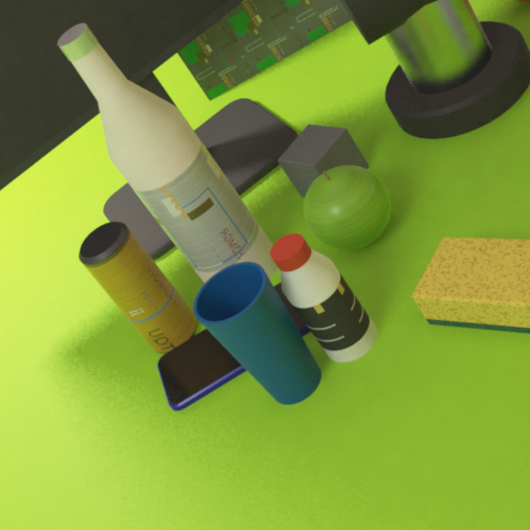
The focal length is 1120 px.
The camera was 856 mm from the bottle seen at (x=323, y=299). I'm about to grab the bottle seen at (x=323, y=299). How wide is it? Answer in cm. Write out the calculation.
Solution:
Distance from the camera = 85.6 cm (from the question)
Edges: (298, 313), (344, 280)
Apparent span = sqrt((344 - 298)**2 + (313 - 280)**2) = 57 px
Real span = distance from the camera * apparent span / focal length = 85.6 * 57 / 1120 = 4.4 cm
